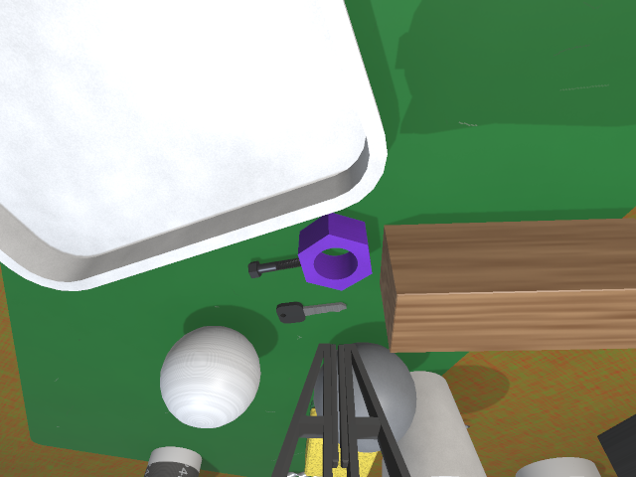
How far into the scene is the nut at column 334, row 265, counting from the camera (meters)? 0.24 m, roughly.
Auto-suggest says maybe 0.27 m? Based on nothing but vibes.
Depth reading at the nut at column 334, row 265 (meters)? About 0.24 m from the camera.
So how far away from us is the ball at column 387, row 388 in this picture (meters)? It's roughly 0.25 m from the lens.
